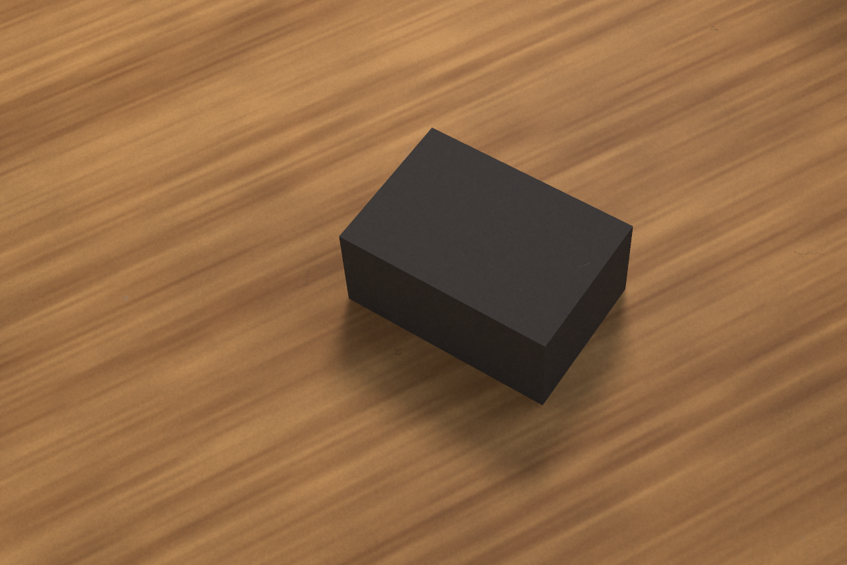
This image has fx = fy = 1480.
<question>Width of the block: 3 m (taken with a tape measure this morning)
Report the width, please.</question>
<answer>I think there's been a mix-up: it looks like 3 in, not 3 m.</answer>
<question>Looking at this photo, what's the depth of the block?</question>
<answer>roughly 15 in</answer>
